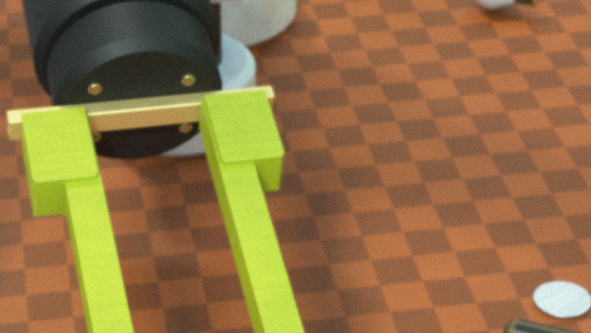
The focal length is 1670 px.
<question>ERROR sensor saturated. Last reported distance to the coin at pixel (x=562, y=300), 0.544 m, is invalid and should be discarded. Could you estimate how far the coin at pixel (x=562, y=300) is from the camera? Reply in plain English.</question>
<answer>Maybe 0.713 m.</answer>
